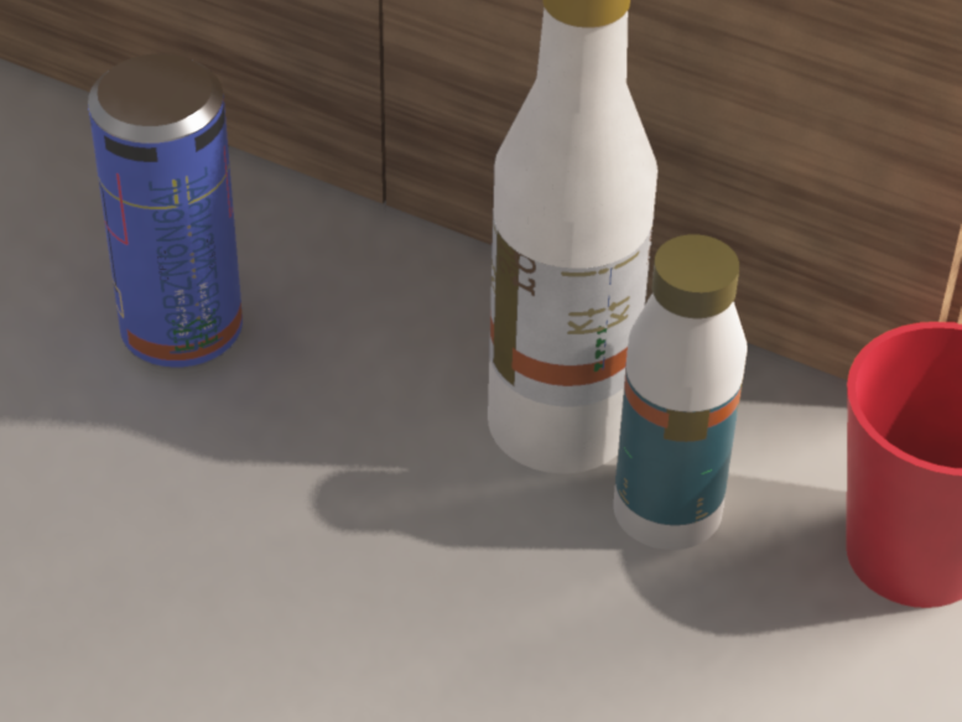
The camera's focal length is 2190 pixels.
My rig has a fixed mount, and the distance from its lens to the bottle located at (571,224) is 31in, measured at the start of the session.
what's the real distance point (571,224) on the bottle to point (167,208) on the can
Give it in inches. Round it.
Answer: around 7in
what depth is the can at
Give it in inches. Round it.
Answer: around 34in
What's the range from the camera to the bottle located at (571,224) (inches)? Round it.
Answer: 31in
